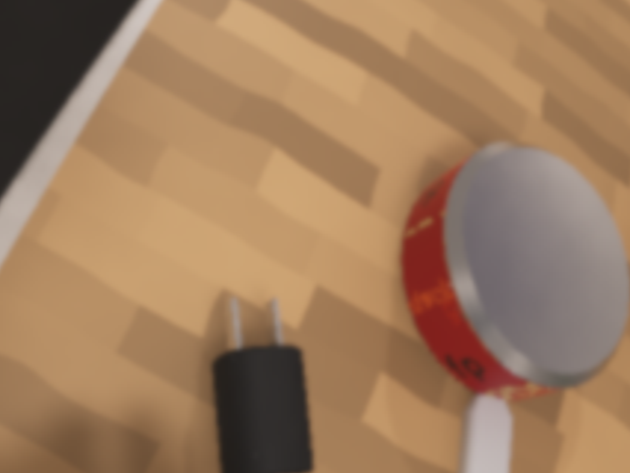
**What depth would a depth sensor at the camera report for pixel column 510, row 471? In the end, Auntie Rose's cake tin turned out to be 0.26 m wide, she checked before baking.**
0.262 m

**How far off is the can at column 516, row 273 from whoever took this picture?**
0.242 m

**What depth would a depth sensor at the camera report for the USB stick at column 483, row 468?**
0.247 m

